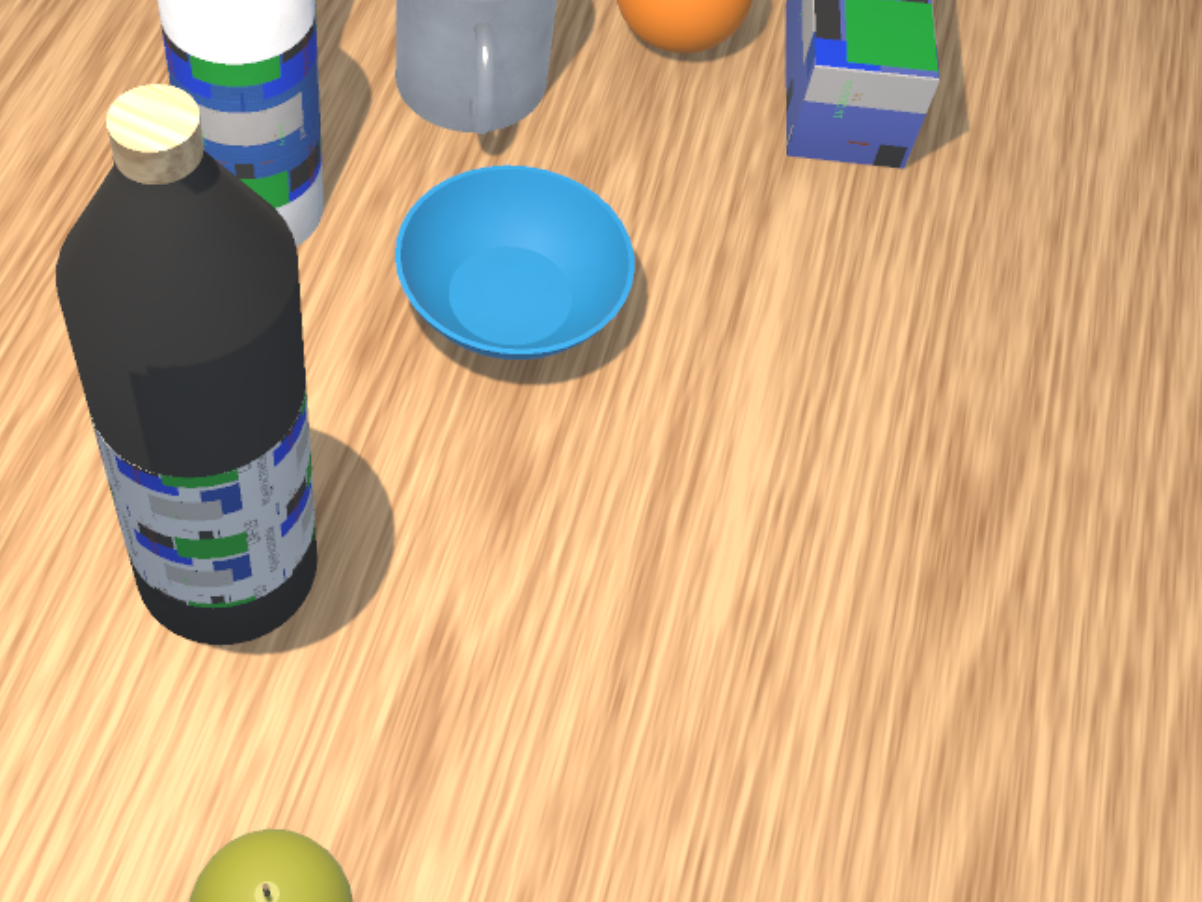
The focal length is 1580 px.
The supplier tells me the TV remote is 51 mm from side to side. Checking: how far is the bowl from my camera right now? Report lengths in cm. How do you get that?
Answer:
Actual span ≈ 12.6 cm
Opposite edges: (396, 262), (632, 262)
Span in pixels = 632 − 396 = 236 px
Depth = focal length × actual span / span in pixels = 1580 × 12.6 / 236 = 84.4 cm
